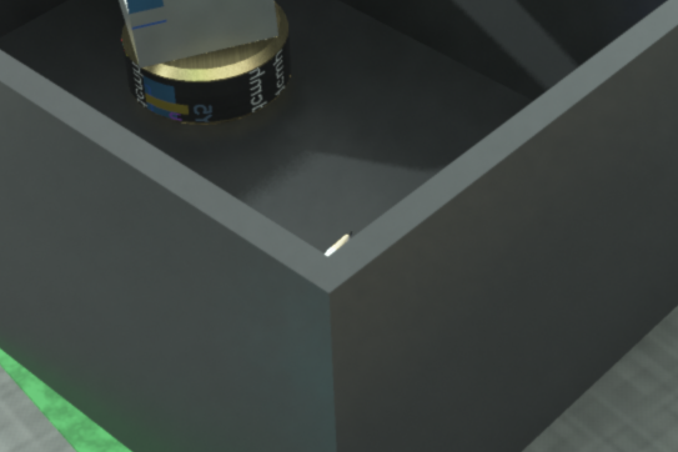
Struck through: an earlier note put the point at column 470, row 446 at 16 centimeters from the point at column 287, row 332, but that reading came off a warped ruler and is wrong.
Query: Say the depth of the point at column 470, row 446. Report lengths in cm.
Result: About 63 centimeters.
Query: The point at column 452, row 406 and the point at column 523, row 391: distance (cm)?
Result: About 5 centimeters.
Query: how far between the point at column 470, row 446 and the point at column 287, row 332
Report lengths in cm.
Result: About 13 centimeters.
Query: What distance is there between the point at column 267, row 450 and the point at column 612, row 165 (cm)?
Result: About 17 centimeters.
